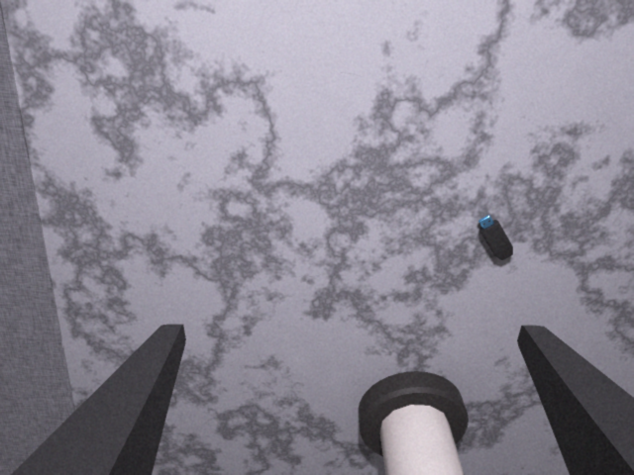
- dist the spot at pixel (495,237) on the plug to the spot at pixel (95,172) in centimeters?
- 26.5cm
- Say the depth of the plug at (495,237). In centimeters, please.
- 32.9cm
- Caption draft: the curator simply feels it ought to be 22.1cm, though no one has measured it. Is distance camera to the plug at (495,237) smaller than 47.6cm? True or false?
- true
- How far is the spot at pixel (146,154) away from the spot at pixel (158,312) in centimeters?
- 12.4cm
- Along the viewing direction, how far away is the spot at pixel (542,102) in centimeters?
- 29.2cm
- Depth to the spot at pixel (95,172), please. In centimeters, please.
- 31.1cm
